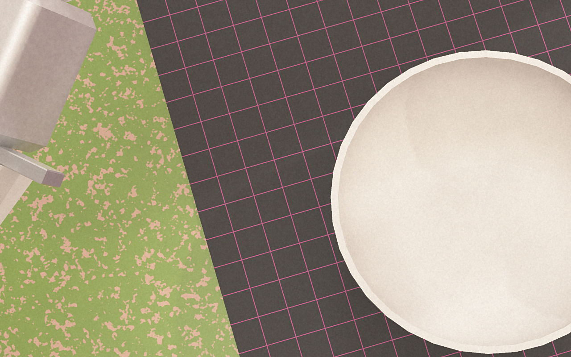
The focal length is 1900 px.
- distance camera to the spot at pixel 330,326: 0.82 metres.
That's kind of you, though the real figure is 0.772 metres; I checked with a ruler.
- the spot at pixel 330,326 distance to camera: 0.772 metres.
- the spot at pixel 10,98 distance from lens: 0.661 metres.
